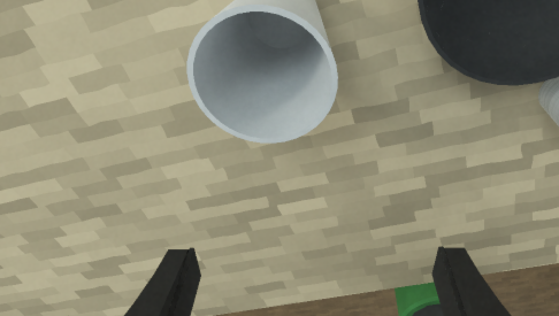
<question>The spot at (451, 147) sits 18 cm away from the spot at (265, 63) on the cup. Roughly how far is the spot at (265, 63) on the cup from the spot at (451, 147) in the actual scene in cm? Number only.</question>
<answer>18</answer>
